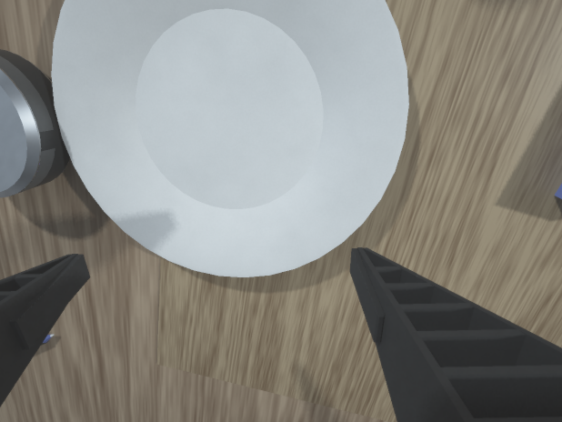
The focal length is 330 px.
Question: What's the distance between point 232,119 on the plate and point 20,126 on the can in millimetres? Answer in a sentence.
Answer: From point 232,119 on the plate to point 20,126 on the can it is 113mm.

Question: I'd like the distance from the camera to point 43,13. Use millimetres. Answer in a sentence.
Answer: Seen from the camera, point 43,13 lies at a depth of 189mm.

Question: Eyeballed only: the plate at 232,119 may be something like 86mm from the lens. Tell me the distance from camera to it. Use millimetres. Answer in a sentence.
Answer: The z-distance from the camera to the plate at 232,119 is 191mm.

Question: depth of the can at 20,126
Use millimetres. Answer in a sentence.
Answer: The can at 20,126 has a depth from the camera of 178mm.

